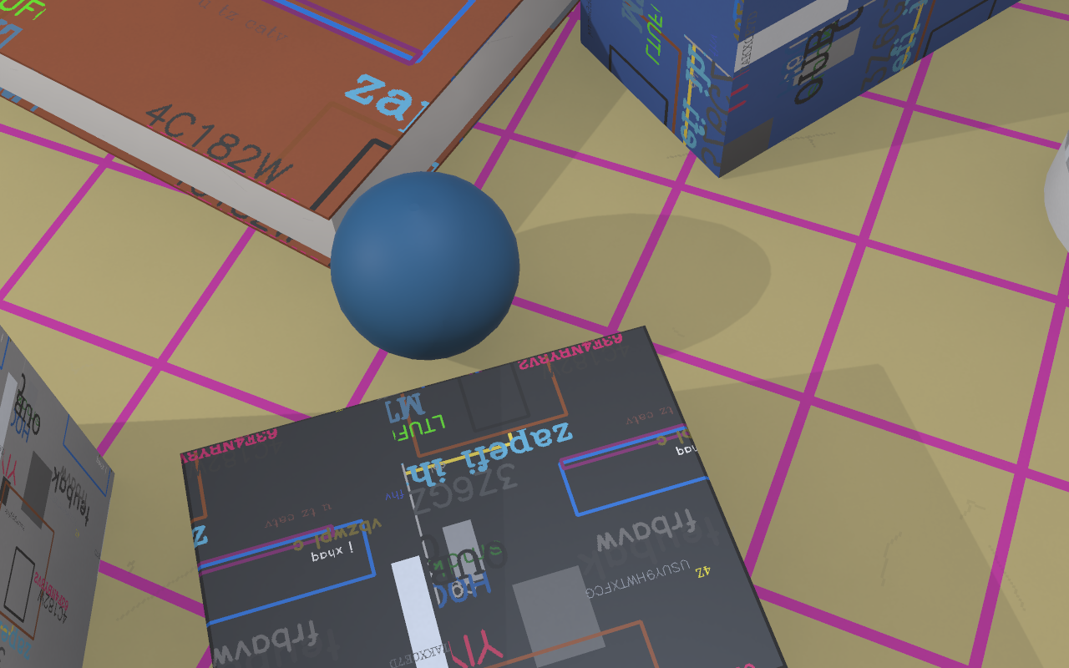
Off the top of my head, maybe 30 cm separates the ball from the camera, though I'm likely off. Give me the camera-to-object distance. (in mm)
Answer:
It's 234 mm away.
